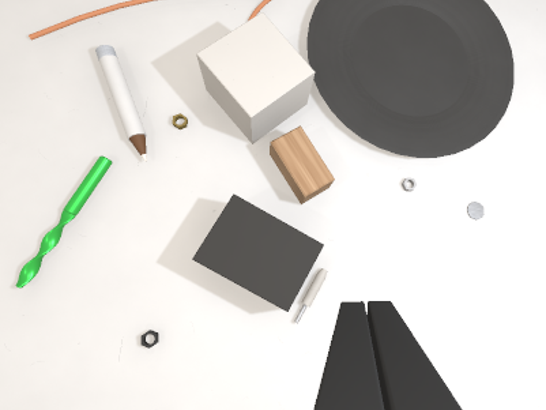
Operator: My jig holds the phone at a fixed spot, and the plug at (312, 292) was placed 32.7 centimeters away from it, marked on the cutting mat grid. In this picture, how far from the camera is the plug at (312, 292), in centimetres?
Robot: 32.7 centimeters.
